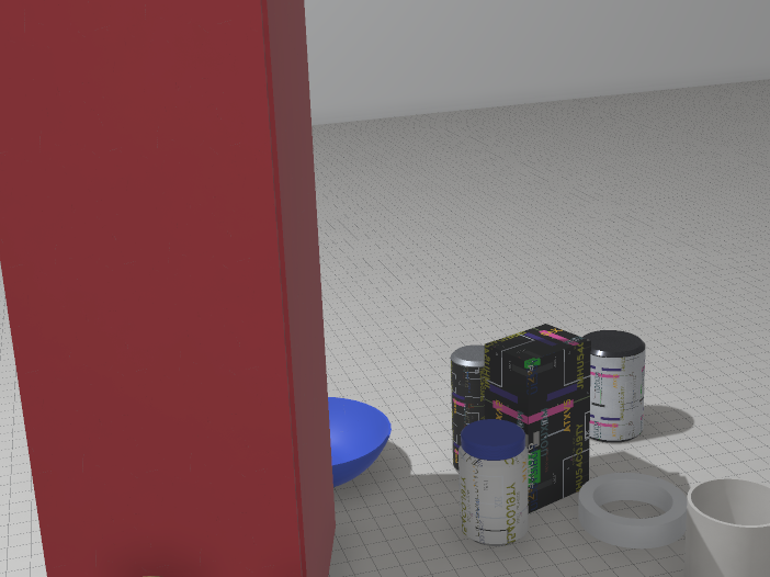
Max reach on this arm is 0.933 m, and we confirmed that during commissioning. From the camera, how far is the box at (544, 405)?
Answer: 1.096 m
